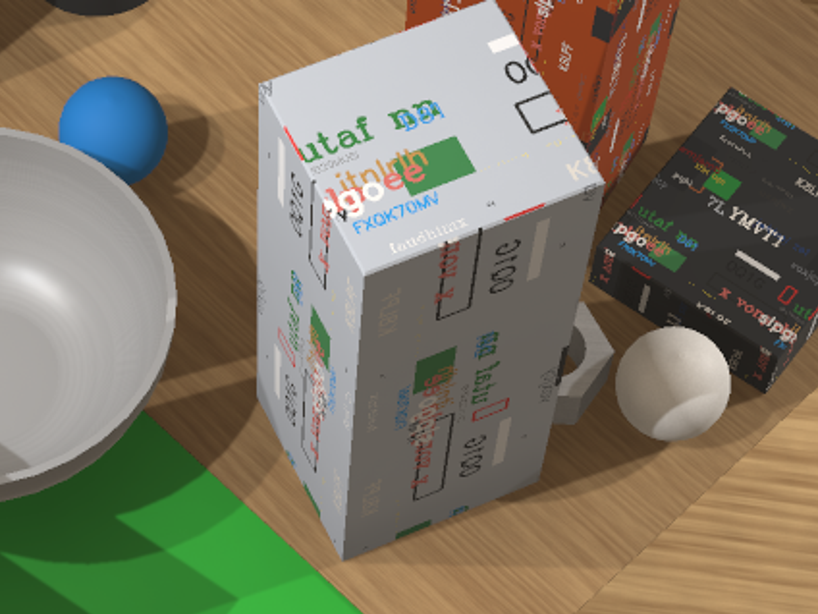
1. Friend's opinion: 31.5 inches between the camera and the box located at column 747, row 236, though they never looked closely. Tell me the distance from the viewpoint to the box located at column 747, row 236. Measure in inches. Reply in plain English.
Looks like 35.6 inches.
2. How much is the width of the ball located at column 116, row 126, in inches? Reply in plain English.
Close to 1.5 inches.
